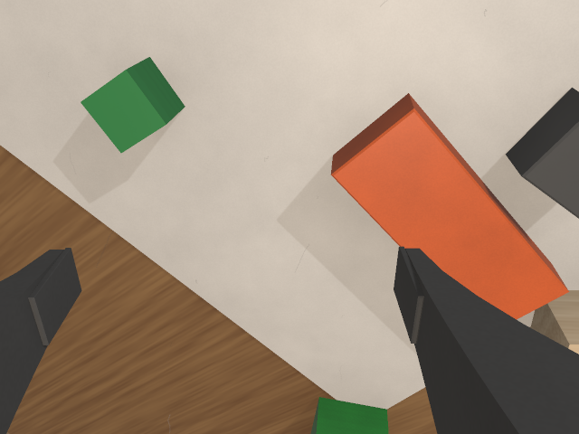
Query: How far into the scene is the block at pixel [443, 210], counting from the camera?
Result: 8.9 inches
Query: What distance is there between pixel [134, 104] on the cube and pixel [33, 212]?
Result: 4.7 inches
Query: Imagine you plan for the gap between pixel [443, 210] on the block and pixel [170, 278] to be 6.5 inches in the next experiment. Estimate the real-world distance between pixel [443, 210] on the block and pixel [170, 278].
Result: 6.7 inches
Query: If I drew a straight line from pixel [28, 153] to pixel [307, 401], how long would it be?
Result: 9.4 inches
